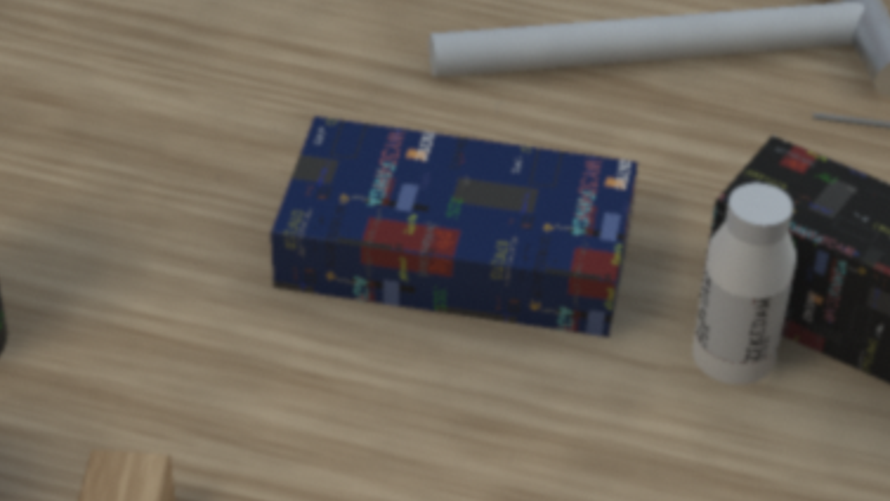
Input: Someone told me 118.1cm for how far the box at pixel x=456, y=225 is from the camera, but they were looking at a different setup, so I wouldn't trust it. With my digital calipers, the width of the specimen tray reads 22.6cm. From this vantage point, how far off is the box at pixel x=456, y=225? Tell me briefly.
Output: The distance between the lens and the box at pixel x=456, y=225 is 101.4cm.
